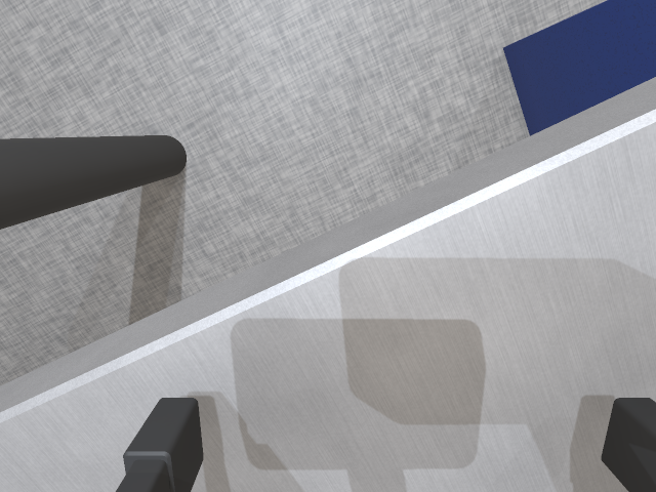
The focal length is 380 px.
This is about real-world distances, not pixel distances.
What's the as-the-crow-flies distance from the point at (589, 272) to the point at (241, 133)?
82 centimeters

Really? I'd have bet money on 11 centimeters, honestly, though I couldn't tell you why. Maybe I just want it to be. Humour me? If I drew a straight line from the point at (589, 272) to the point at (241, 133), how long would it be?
82 centimeters

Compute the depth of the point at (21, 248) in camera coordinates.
89 centimeters

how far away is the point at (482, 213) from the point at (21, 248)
110.6 centimeters

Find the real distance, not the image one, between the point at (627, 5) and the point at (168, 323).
65.7 centimeters

